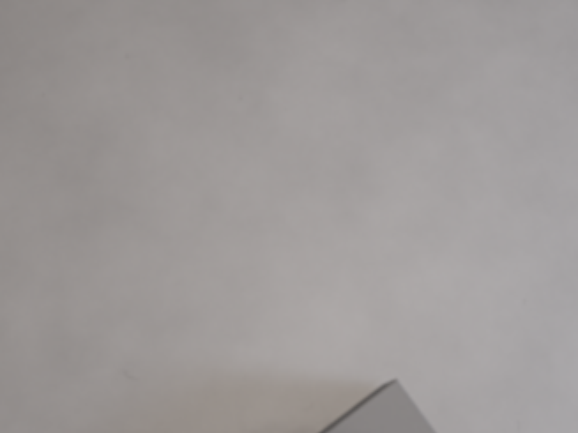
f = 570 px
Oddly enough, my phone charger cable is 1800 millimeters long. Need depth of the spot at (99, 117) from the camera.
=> 361 millimeters
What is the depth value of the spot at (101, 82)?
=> 369 millimeters
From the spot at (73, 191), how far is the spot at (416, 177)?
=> 199 millimeters
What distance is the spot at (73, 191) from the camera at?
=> 346 millimeters
